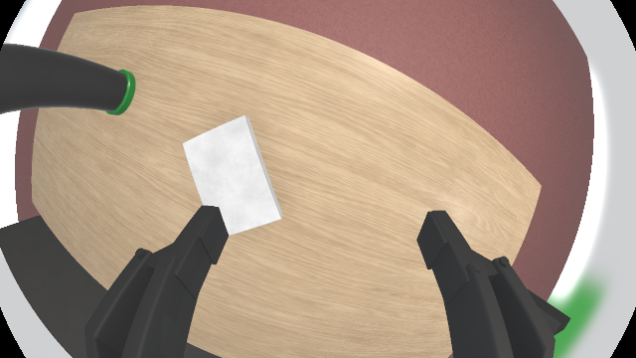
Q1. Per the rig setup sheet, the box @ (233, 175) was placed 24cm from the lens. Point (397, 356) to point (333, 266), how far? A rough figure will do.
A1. 31cm.

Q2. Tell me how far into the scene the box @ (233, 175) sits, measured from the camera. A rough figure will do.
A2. 24cm.

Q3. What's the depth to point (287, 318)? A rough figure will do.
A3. 30cm.

